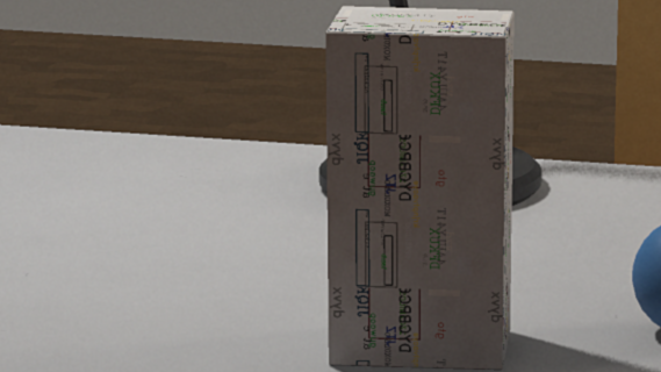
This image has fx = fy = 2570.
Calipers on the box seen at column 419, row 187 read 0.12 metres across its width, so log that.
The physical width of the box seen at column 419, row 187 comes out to 0.12 metres.
